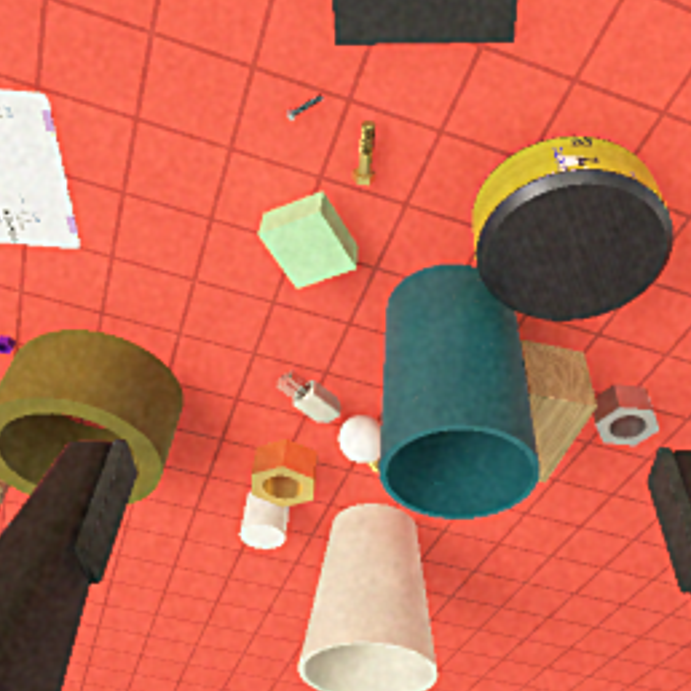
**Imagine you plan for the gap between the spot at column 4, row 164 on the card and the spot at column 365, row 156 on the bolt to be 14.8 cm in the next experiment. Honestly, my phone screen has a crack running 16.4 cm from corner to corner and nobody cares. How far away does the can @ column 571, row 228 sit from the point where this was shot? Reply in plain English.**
The can @ column 571, row 228 sits 30.4 cm from the camera.

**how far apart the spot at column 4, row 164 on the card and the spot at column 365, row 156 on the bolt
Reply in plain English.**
Going straight from the spot at column 4, row 164 on the card to the spot at column 365, row 156 on the bolt covers 16.8 cm.

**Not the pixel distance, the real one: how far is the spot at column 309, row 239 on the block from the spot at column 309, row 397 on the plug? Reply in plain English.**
The segment joining the spot at column 309, row 239 on the block and the spot at column 309, row 397 on the plug has a length of 11.9 cm.

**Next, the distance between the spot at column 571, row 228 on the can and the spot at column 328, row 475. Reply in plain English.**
In the real scene, the spot at column 571, row 228 on the can and the spot at column 328, row 475 are separated by 26.3 cm, point to point.

